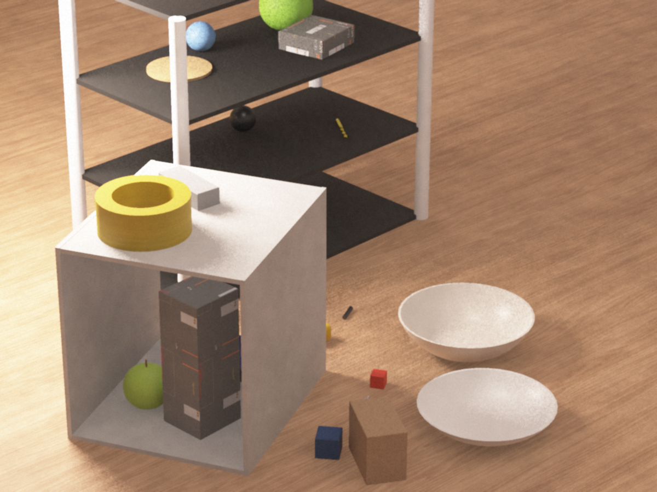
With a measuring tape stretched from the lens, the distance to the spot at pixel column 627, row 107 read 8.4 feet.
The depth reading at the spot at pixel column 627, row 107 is 8.4 feet.
